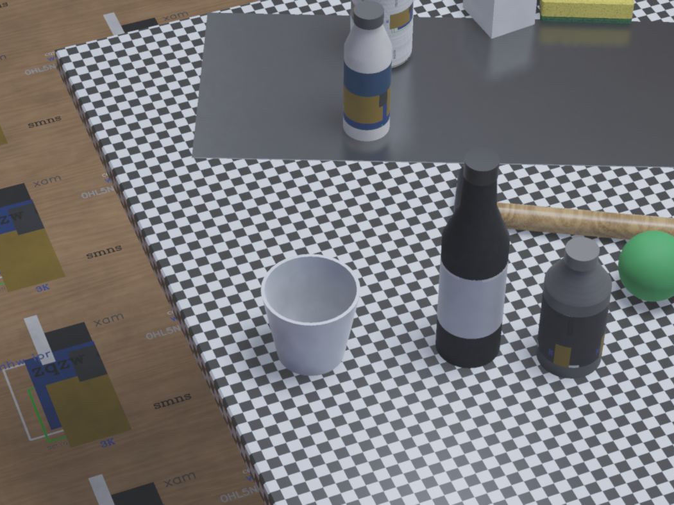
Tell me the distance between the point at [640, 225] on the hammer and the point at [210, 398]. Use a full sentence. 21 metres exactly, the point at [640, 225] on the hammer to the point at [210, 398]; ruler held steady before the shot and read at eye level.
About 0.93 metres, going by the photo. Is 21 metres a typo?
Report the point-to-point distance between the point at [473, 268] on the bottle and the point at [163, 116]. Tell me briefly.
I'd say 0.48 metres.
